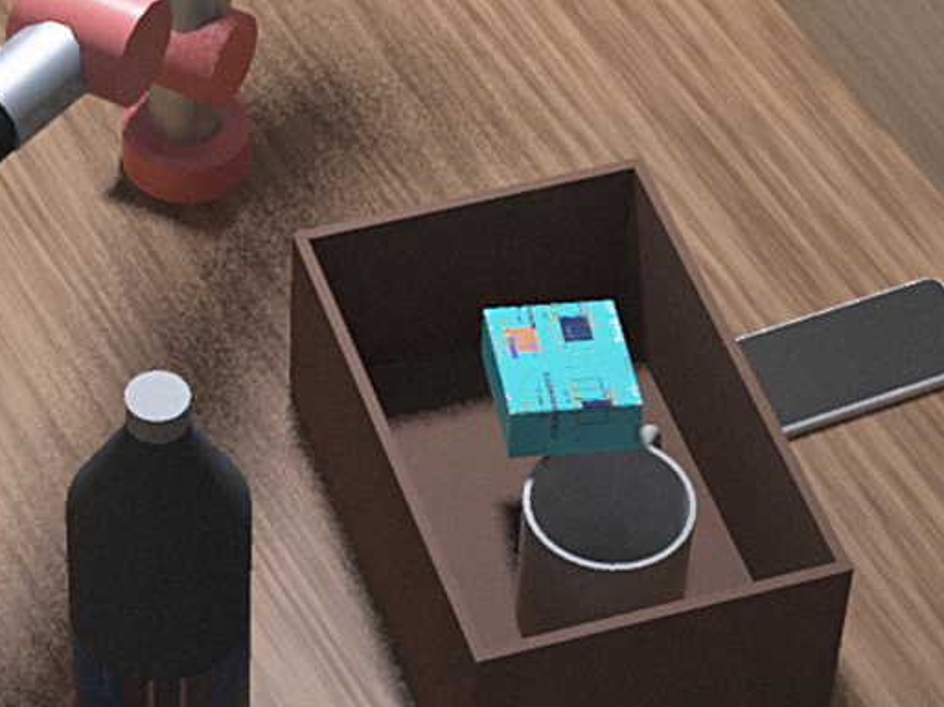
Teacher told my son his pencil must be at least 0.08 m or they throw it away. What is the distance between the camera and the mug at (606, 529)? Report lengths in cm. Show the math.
True size ~ 9.7 cm
Endpoints: (519, 548), (694, 505)
Size in the image = sqrt((694 - 519)**2 + (548 - 505)**2) = 180 px
Focal length ~ 4230 px
Distance from the camera = focal length * true size / size in the image = 4230 * 9.7 / 180 = 227.9 cm
